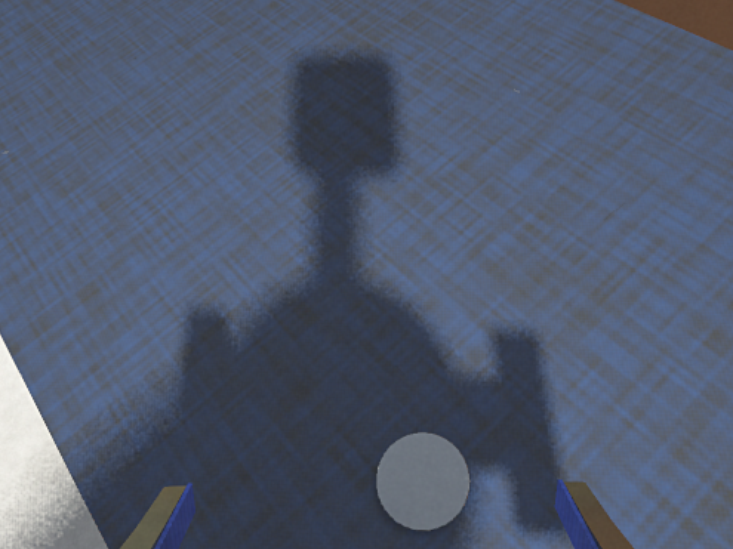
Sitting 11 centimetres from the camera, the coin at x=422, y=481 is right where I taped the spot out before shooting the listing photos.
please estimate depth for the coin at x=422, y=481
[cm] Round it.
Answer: 11
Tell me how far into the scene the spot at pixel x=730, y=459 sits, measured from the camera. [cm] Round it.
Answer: 10
